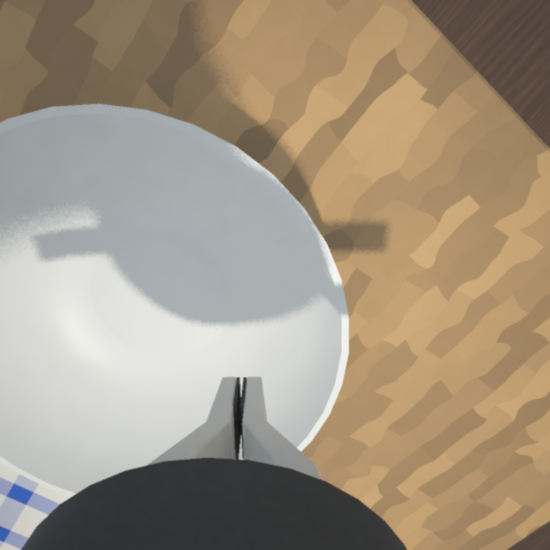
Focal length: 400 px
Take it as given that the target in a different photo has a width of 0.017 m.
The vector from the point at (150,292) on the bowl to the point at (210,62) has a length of 0.12 m.
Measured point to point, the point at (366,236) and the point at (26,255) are 0.173 m apart.
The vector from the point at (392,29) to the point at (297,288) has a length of 0.124 m.
